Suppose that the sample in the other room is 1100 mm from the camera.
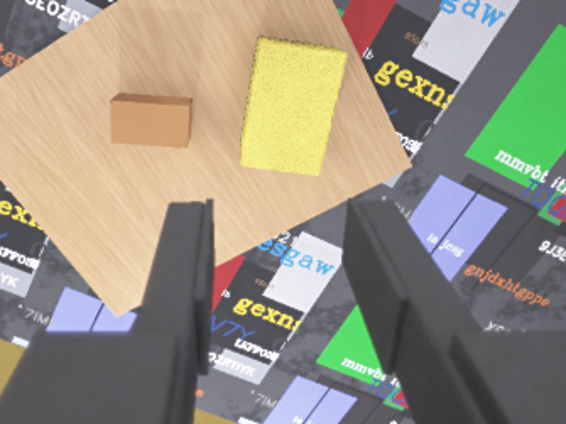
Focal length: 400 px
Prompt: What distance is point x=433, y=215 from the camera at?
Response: About 449 mm from the camera.

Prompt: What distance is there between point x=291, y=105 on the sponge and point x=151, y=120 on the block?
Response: That's roughly 120 mm.

